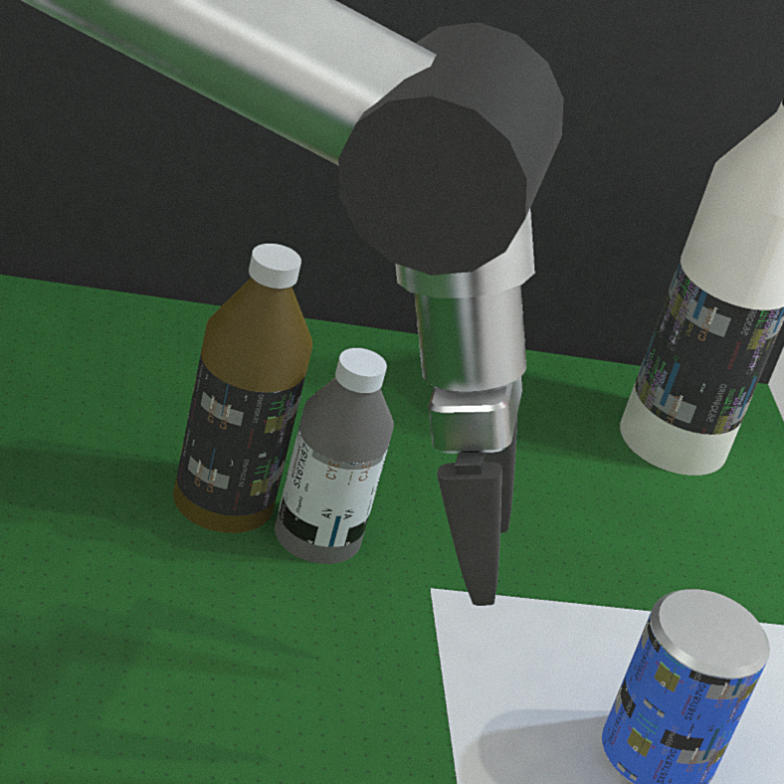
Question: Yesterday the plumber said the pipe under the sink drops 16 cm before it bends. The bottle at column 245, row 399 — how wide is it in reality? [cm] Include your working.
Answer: Distance from the camera ≈ 112.0 cm
Edges: (196, 377), (300, 398)
Size in the image = √((300 - 196)² + (398 - 377)²) = 106 px
Focal length ≈ 1780 px
Actual size = distance from the camera × size in the image / focal length = 112.0 × 106 / 1780 = 6.7 cm
